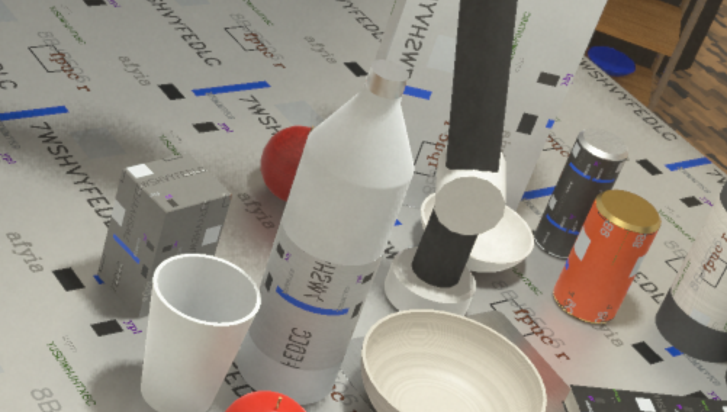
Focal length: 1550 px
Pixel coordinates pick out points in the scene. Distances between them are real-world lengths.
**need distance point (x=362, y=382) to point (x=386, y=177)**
~0.248 m

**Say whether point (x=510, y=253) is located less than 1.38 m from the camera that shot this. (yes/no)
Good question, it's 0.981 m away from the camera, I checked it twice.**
yes

